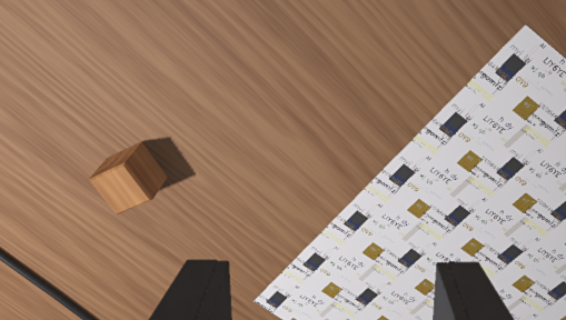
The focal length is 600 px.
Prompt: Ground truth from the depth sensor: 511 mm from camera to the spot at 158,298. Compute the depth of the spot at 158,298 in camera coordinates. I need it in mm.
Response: 511 mm

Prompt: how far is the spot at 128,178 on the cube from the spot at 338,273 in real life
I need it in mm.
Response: 172 mm

